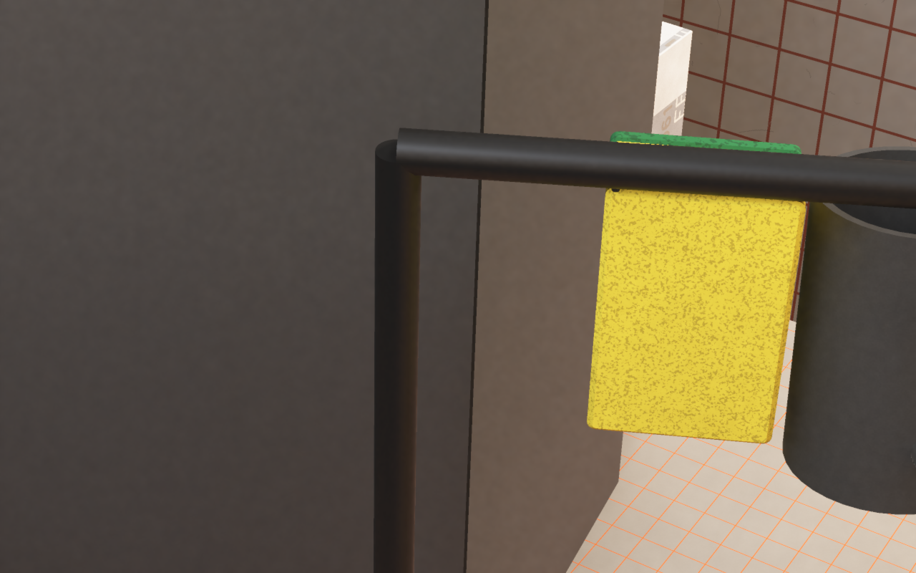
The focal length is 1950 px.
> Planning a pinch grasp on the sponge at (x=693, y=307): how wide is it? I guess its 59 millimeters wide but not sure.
Around 63 millimeters
